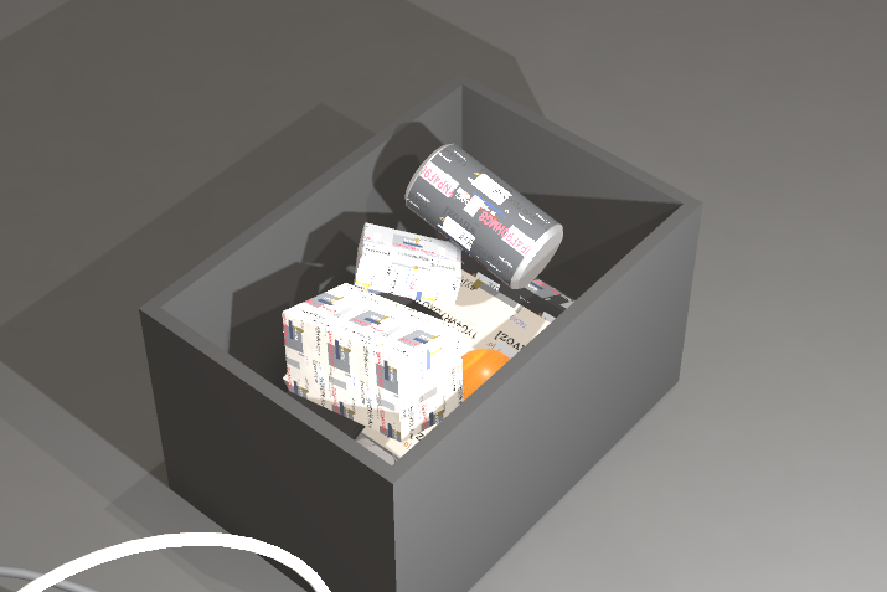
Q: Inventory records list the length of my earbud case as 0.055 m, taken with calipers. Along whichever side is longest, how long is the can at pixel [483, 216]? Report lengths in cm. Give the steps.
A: Distance ~ 143.6 cm
Endpoints: (420, 166), (546, 264)
Span in the image = sqrt((546 - 420)**2 + (264 - 166)**2) = 160 px
Focal length ~ 1760 px
Real span = distance * span in the image / focal length = 143.6 * 160 / 1760 = 13.1 cm
